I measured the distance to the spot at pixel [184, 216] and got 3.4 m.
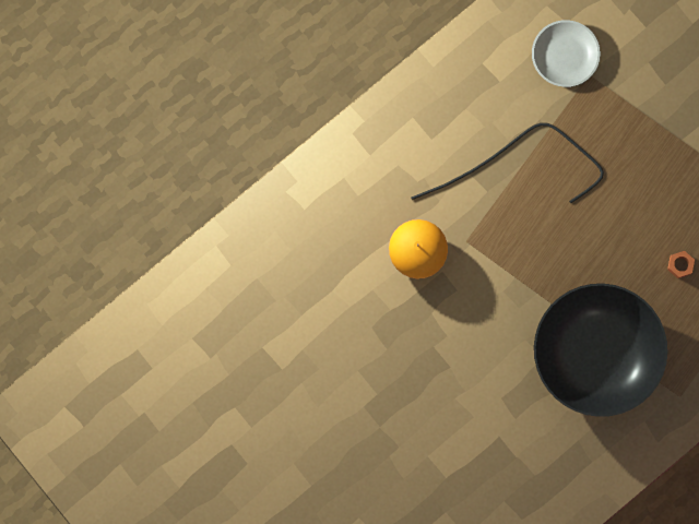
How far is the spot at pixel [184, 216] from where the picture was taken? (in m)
3.4 m
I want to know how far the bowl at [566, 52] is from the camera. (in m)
2.5 m
